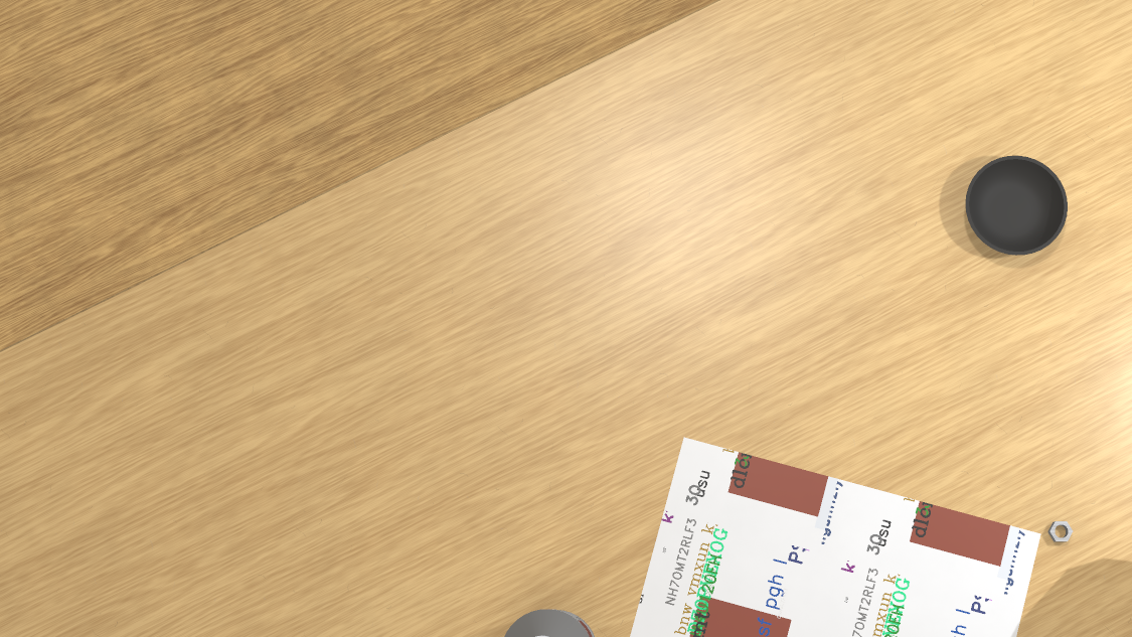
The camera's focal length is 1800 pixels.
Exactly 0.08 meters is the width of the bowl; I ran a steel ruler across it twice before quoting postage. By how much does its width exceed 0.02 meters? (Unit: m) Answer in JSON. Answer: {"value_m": 0.06}
